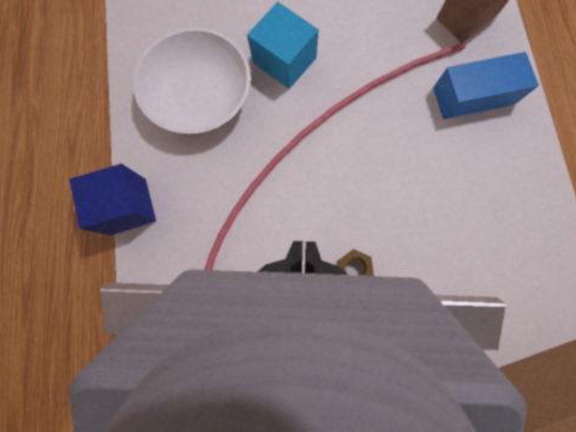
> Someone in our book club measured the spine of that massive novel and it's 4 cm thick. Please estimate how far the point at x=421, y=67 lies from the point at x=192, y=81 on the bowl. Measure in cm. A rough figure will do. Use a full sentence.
The 3D distance between the point at x=192, y=81 on the bowl and the point at x=421, y=67 comes to 21 cm.
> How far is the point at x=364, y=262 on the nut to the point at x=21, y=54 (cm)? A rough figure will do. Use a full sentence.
Going straight from the point at x=364, y=262 on the nut to the point at x=21, y=54 covers 36 cm.
